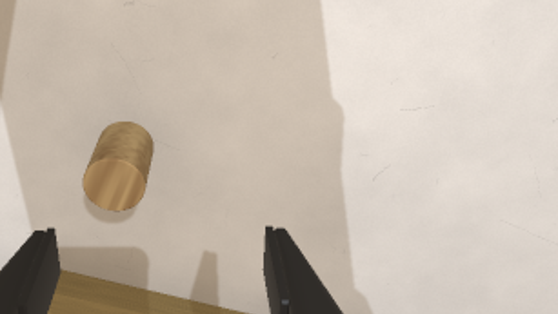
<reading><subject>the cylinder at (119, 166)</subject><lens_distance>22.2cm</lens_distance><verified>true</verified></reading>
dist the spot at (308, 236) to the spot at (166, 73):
12.2cm.
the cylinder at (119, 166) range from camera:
22.2cm.
